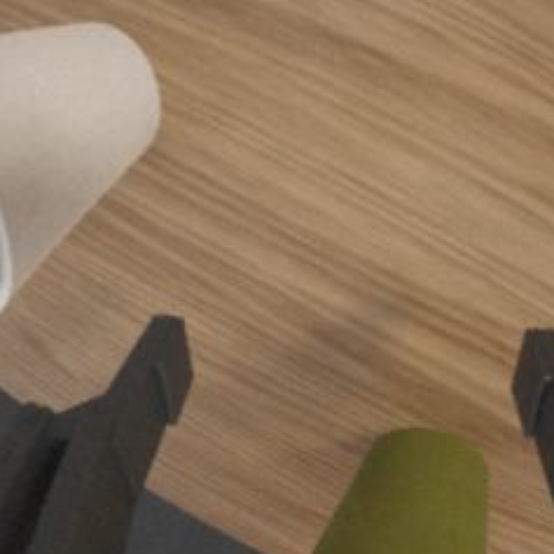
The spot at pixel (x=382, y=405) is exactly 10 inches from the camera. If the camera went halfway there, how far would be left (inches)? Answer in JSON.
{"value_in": 5}
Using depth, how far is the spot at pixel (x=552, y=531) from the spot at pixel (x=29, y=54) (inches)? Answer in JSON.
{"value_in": 13}
